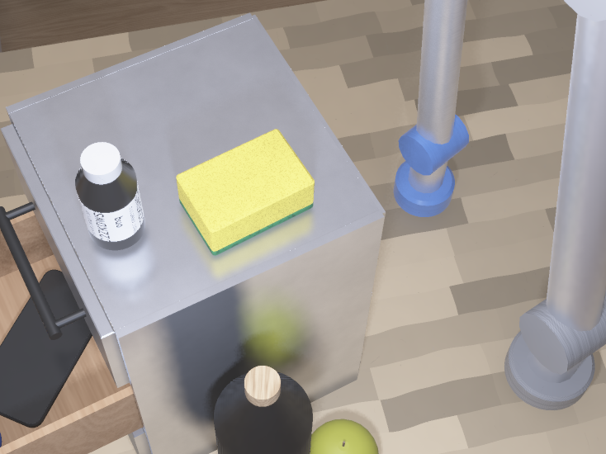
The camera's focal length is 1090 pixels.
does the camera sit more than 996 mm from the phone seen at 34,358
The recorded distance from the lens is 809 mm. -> no
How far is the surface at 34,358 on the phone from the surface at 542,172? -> 497 mm
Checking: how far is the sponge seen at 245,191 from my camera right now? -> 655 mm
